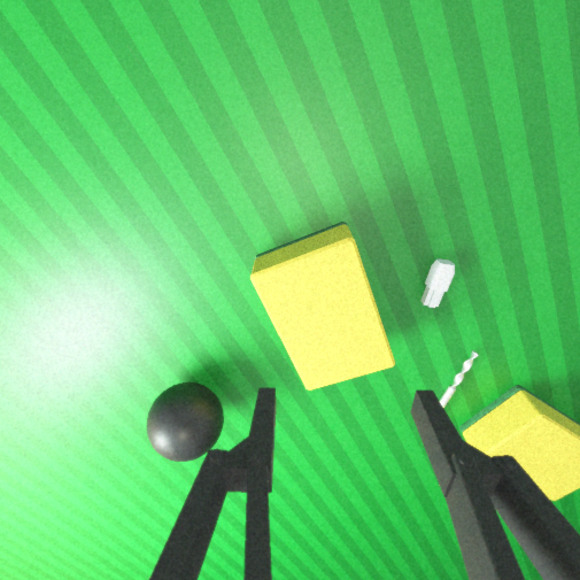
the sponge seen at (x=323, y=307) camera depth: 23.6 centimetres.
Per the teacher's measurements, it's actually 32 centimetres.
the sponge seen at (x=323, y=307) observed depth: 32 centimetres.
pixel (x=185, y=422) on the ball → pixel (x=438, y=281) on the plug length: 30.5 centimetres.
